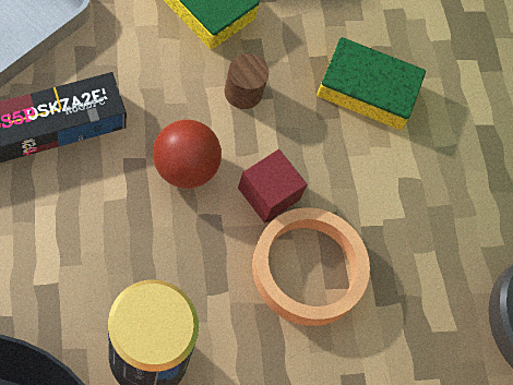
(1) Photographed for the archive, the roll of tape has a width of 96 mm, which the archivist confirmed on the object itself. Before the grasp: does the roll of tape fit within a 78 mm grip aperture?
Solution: no
